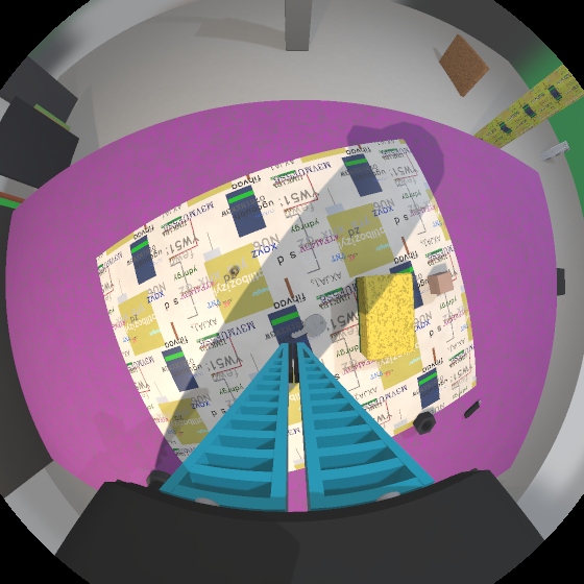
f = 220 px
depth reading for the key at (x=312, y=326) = 258 millimetres
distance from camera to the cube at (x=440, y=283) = 236 millimetres
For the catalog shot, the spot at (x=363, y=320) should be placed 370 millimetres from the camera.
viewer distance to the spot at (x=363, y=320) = 240 millimetres
